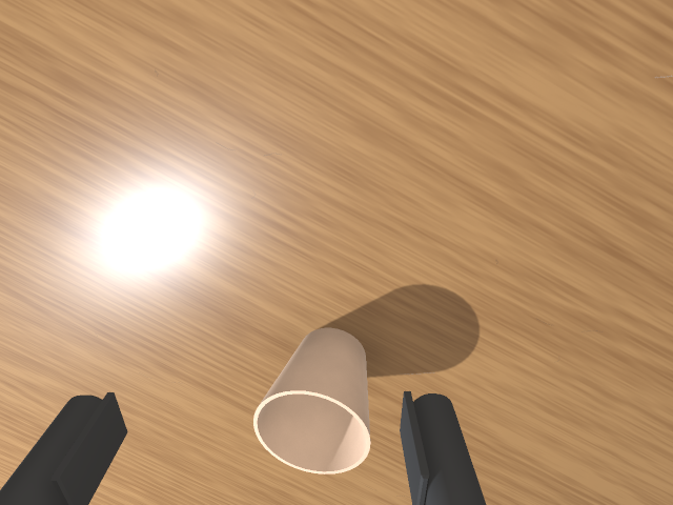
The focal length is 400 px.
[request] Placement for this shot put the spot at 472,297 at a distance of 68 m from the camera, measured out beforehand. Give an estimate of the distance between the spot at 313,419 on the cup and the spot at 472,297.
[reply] 0.17 m.
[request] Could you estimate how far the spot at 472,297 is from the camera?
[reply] Roughly 0.31 m. The 68 m figure must have the wrong number or unit.
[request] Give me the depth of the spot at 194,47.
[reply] 0.26 m.
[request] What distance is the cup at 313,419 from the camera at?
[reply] 0.34 m.
